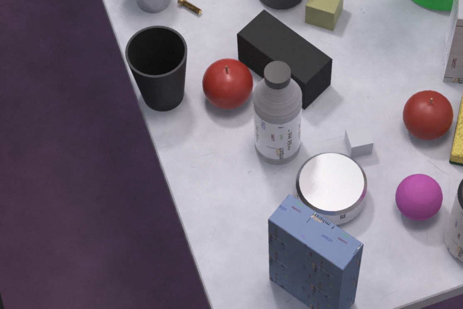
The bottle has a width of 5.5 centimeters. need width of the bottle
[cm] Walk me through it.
Real size ≈ 5.5 cm (your figure)
Answer: 5.5 cm
